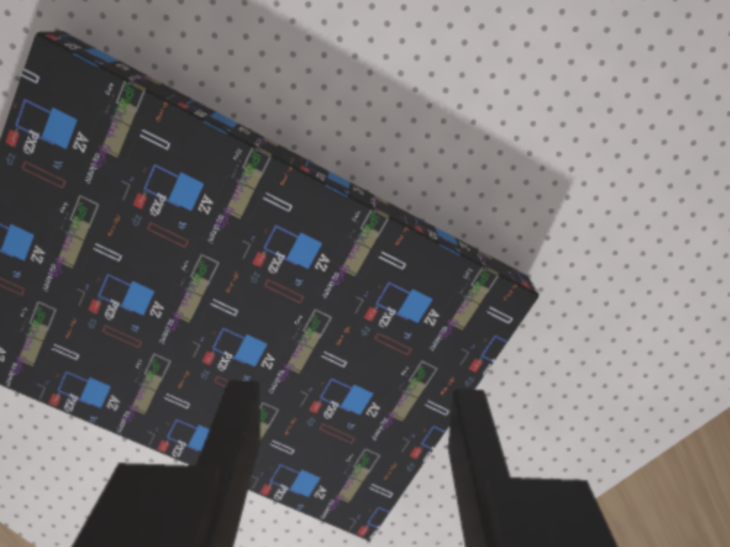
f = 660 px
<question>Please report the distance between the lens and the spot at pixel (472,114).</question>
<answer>266 mm</answer>
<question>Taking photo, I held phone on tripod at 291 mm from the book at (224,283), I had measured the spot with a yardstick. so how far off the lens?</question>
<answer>291 mm</answer>
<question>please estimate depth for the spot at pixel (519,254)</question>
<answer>312 mm</answer>
